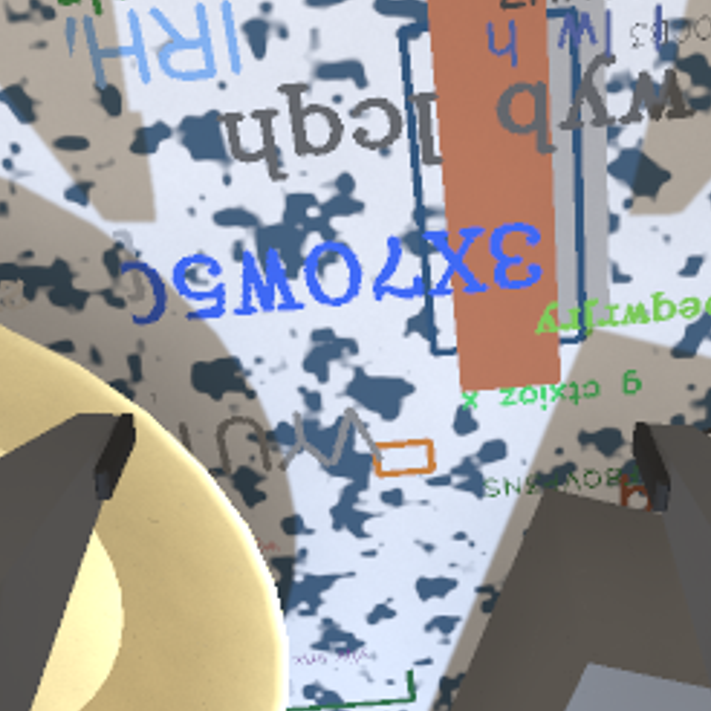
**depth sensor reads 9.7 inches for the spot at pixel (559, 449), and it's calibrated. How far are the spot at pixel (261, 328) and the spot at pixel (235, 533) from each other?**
approximately 1.8 inches

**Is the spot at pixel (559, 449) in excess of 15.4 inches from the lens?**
nope

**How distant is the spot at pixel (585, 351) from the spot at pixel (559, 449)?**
approximately 1.1 inches

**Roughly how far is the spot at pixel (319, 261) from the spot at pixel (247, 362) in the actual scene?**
approximately 1.3 inches

